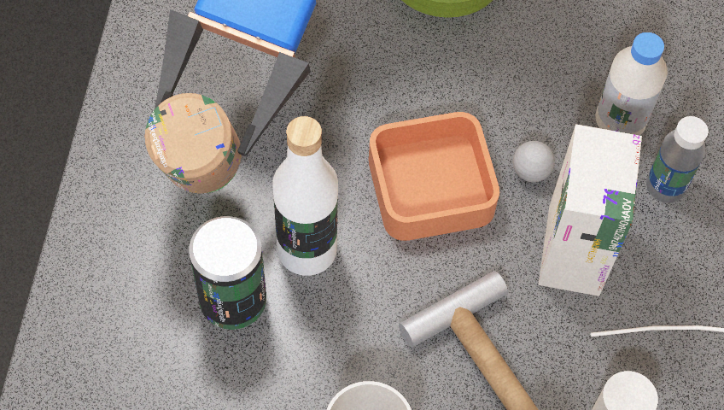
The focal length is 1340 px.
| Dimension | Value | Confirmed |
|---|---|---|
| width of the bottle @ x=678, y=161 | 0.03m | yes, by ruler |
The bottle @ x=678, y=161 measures 0.03m across.
